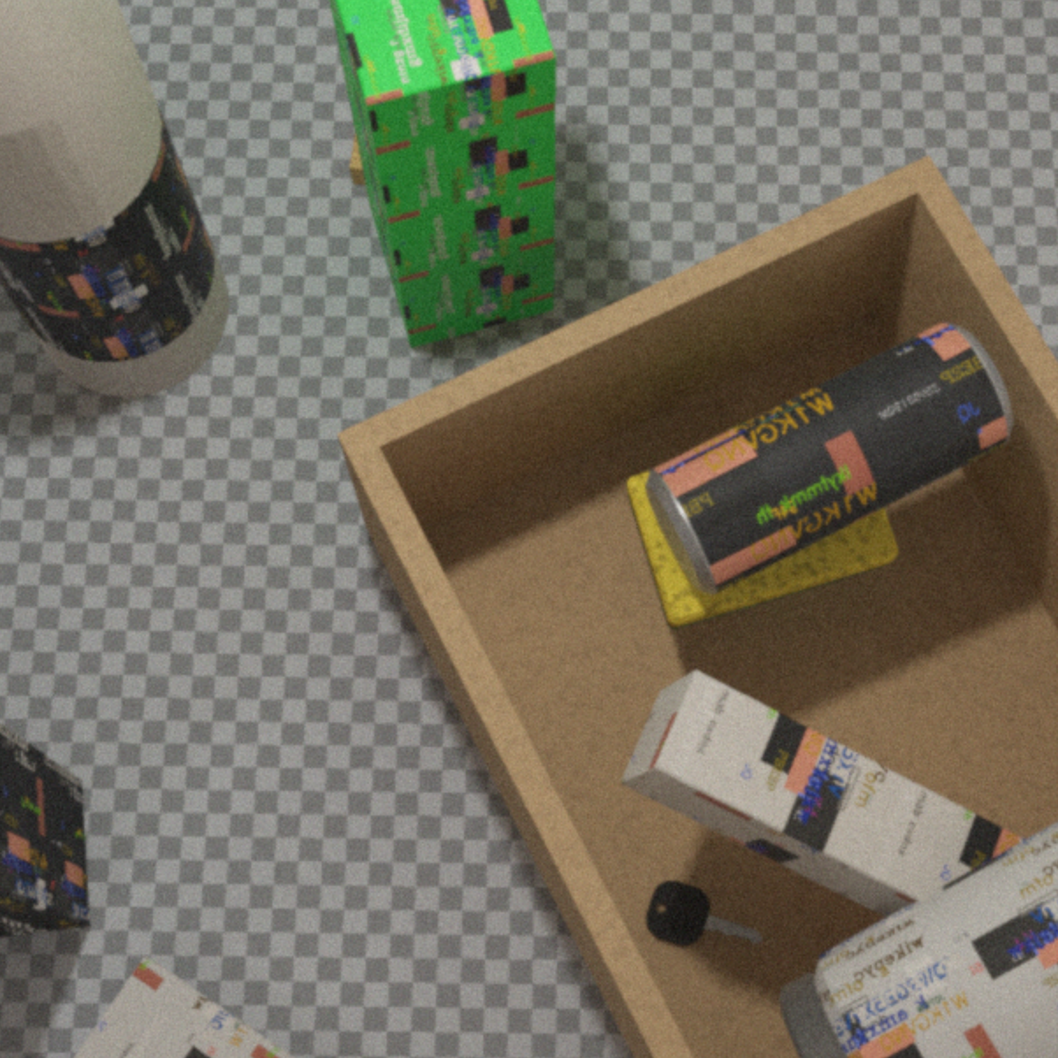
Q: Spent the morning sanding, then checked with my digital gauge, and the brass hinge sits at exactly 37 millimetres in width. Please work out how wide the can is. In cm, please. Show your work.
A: Depth ≈ 69.6 cm
Edge pixels: (800, 394), (863, 518)
Size in pixels = √((863 − 800)² + (518 − 394)²) = 139 px
Focal length ≈ 1860 px
Real size = depth × size in pixels / focal length = 69.6 × 139 / 1860 = 5.2 cm
